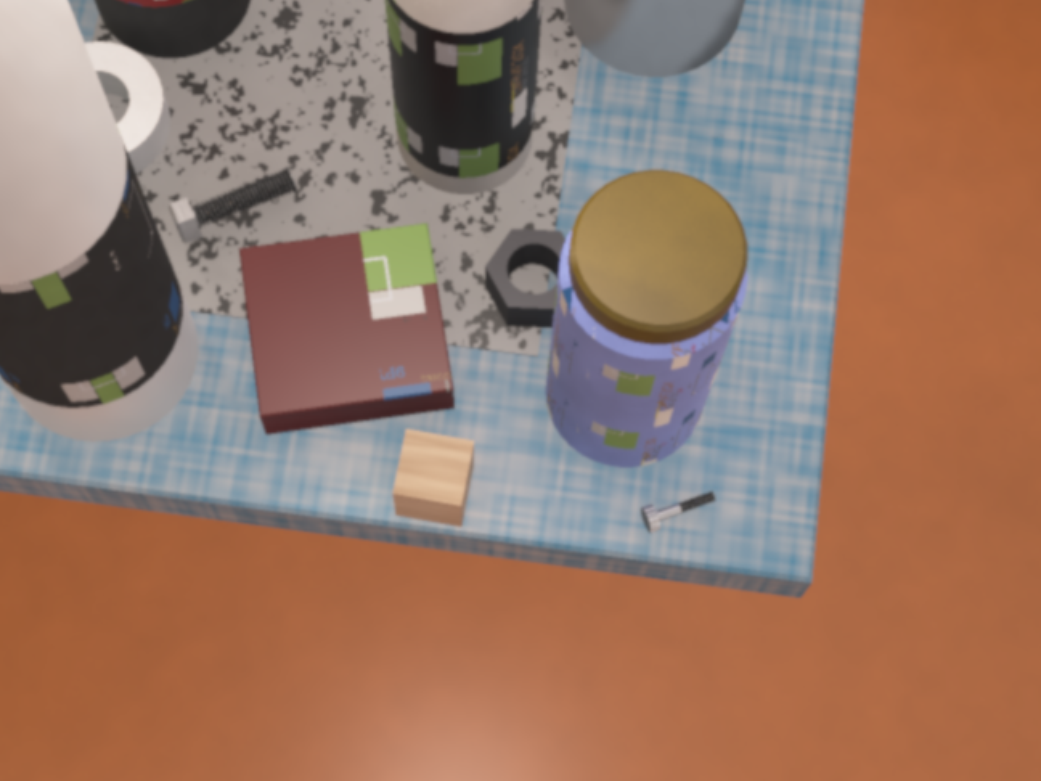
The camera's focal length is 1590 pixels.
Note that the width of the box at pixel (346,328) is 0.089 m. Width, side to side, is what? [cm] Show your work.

Physical size = 8.9 cm (as stated)
There's nothing to calculate: the width is 8.9 cm.
